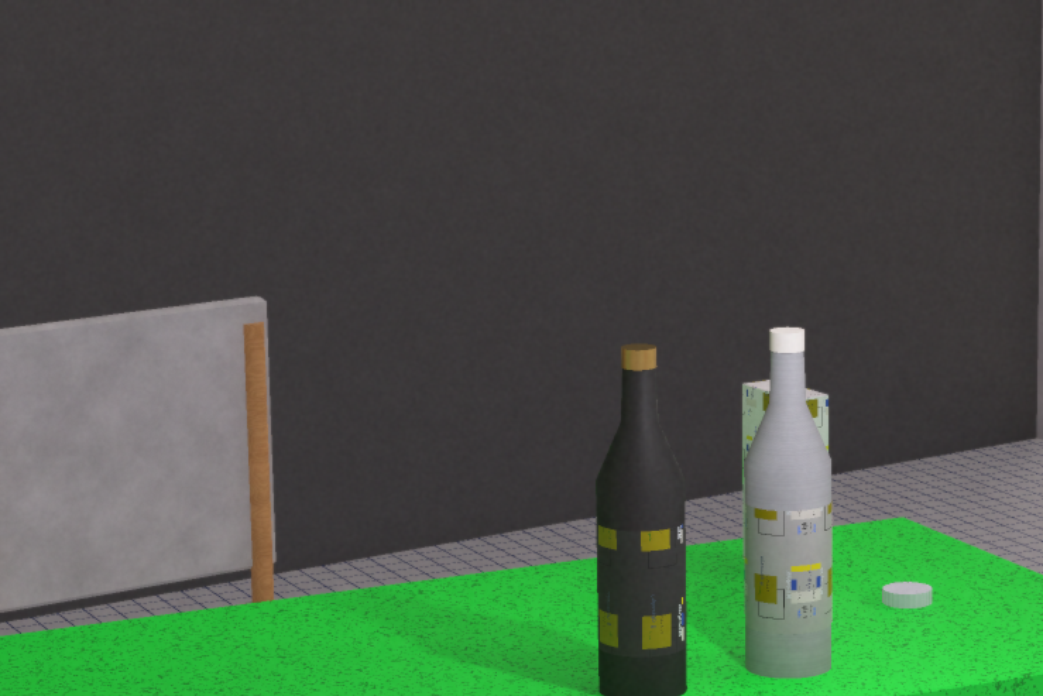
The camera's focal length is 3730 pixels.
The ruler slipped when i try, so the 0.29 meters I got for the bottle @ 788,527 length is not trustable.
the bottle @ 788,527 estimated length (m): 0.31
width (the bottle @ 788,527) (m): 0.07
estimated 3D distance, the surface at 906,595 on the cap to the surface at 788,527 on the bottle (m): 0.29
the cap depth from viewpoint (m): 3.47
